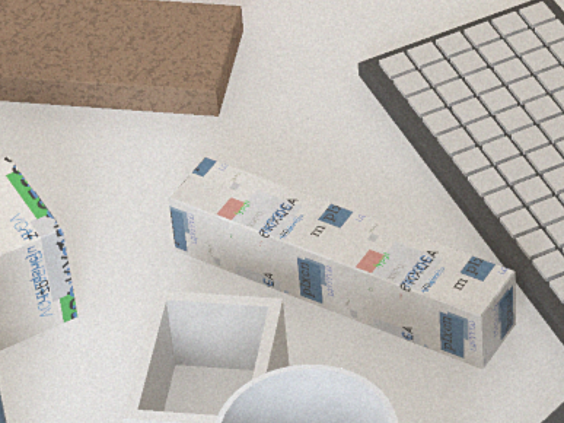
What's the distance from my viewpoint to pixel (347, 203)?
1.61 m
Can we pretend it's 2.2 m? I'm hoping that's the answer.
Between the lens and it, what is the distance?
1.61 m
